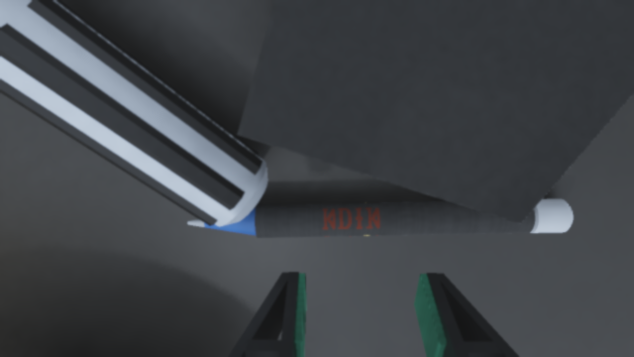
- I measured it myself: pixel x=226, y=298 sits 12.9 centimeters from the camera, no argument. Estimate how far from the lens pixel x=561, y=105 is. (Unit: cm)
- 5.6 centimeters
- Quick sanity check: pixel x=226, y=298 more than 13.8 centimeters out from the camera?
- no
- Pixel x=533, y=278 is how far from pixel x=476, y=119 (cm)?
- 8.9 centimeters
